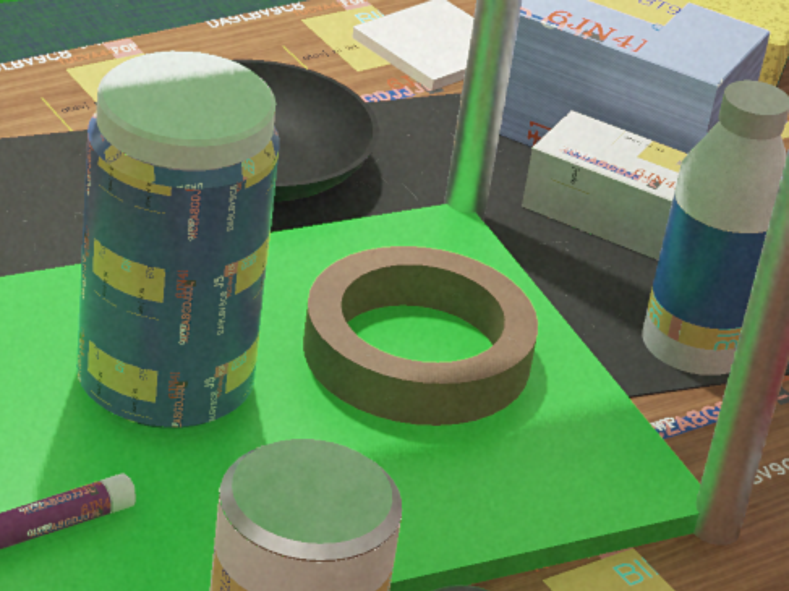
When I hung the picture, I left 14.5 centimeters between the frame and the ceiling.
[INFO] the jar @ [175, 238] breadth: 7.9 centimeters
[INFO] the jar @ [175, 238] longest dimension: 16.4 centimeters
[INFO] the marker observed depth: 95.7 centimeters
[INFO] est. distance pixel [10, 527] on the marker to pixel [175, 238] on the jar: 13.6 centimeters
